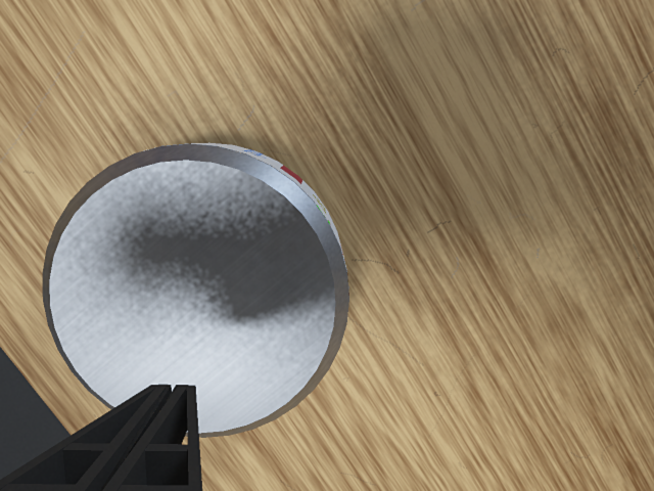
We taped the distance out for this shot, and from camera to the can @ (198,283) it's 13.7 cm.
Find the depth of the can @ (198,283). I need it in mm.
137 mm

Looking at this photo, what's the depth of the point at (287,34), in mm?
roughly 158 mm

